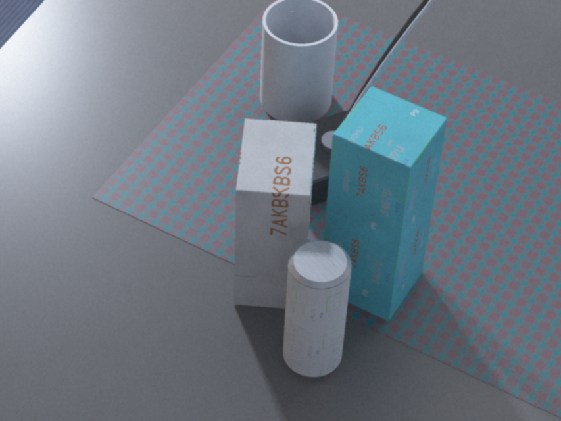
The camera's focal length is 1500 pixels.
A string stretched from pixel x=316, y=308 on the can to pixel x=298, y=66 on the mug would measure 32 centimetres.
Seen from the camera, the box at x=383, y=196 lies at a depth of 127 centimetres.
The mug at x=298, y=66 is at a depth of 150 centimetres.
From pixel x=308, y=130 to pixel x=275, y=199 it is 8 centimetres.
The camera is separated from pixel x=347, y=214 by 132 centimetres.
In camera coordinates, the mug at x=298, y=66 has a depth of 150 centimetres.
